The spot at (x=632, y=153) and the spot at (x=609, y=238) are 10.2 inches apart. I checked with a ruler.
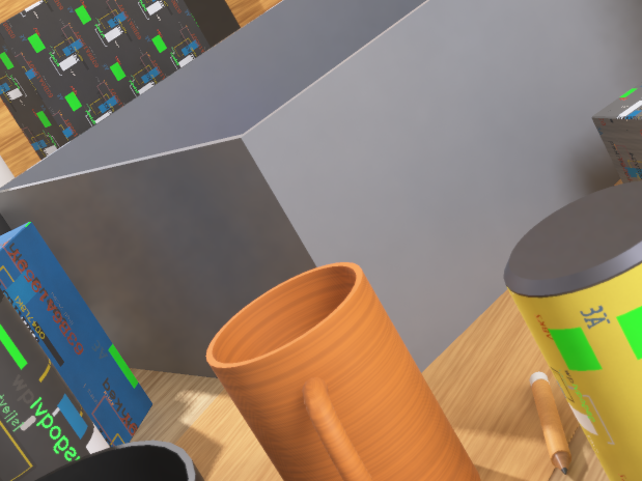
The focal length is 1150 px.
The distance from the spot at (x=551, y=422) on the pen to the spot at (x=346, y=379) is 4.3 inches.
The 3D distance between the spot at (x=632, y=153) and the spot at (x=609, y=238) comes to 10.2 inches.
